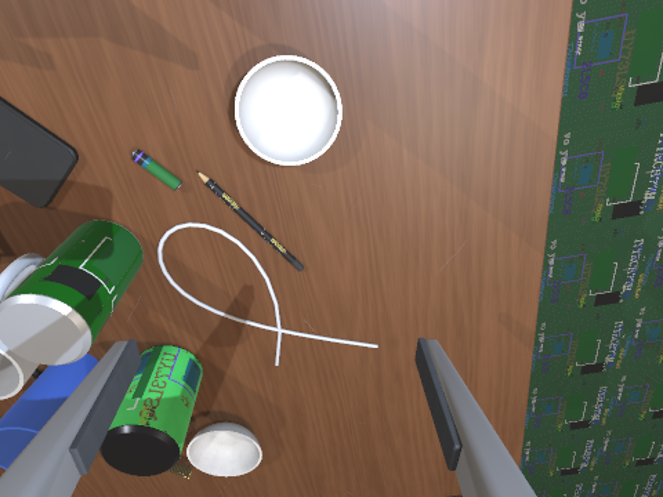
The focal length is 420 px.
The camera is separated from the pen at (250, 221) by 37.9 cm.
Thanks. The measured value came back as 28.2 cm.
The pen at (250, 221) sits 28.2 cm from the camera.
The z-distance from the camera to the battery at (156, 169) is 25.8 cm.
